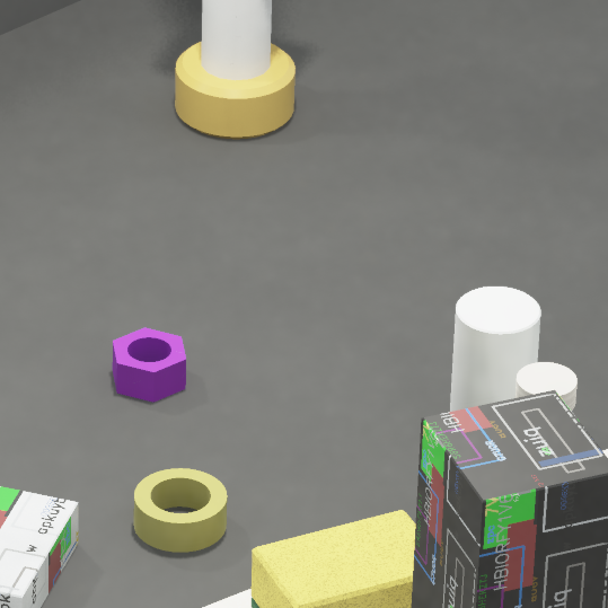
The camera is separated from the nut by 2.42 meters.
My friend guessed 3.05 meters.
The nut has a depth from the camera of 2.42 meters.
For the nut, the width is 0.04 meters.
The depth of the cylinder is 2.37 meters.
